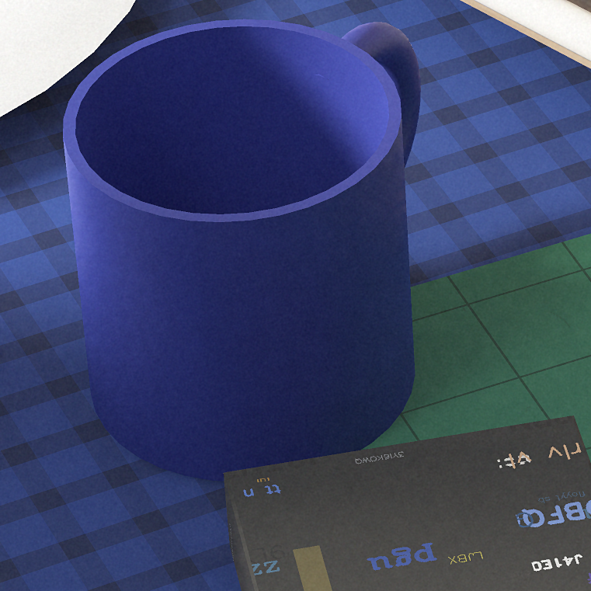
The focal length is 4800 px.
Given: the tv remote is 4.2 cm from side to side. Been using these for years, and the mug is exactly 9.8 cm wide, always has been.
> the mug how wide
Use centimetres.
9.8 cm.
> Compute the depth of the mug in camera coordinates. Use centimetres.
138.1 cm.
